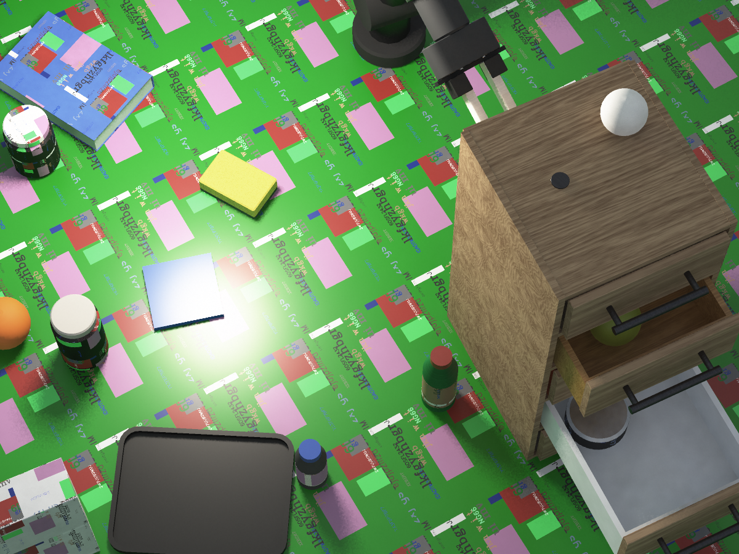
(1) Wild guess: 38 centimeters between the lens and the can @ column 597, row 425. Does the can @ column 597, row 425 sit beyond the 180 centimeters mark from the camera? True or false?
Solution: True.
